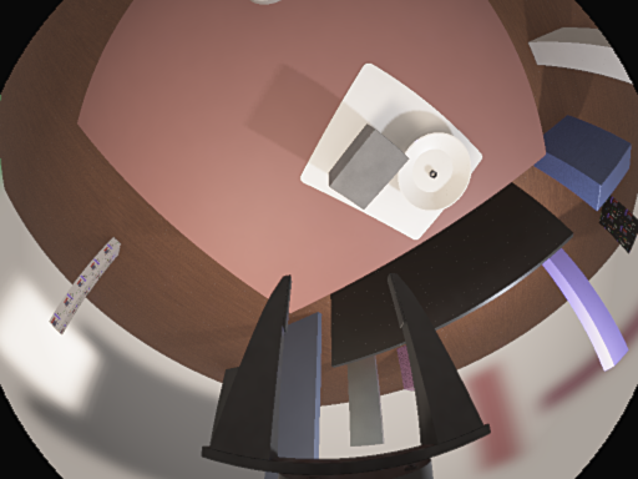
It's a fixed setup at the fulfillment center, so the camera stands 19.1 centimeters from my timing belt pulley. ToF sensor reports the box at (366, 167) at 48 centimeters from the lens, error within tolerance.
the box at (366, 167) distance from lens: 48 centimeters
